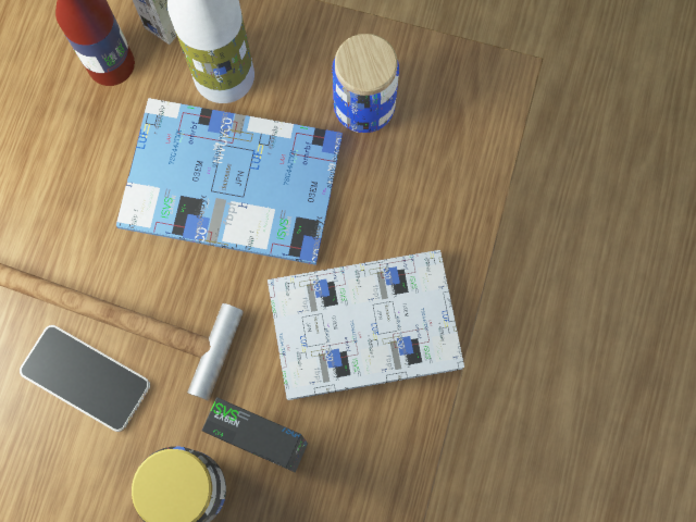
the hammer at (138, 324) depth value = 45 inches
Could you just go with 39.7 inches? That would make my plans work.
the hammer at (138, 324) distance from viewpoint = 45 inches
